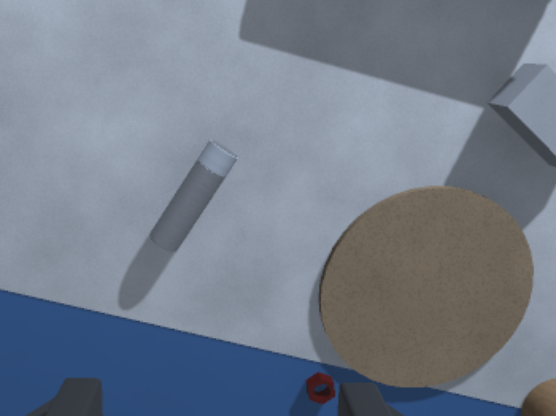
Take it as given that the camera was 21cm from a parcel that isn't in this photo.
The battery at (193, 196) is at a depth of 23cm.
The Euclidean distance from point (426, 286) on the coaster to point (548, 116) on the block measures 9.1cm.
